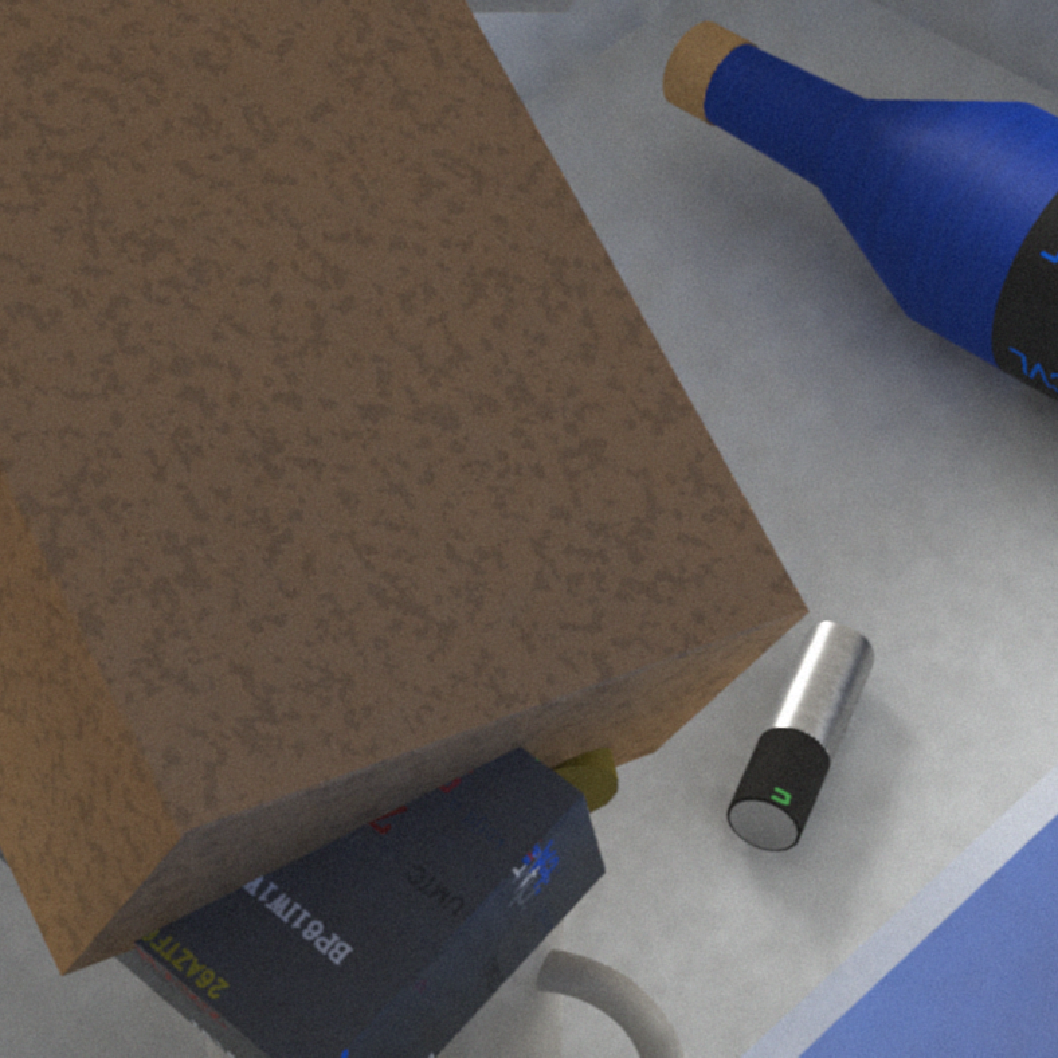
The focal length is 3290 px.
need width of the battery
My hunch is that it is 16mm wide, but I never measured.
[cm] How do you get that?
Distance from the camera ~ 90.0 cm
Endpoints: (766, 721), (835, 751)
Size in the image = sqrt((835 - 766)**2 + (751 - 721)**2) = 75 px
Physical size = distance from the camera * size in the image / focal length = 90.0 * 75 / 3290 = 2.1 cm
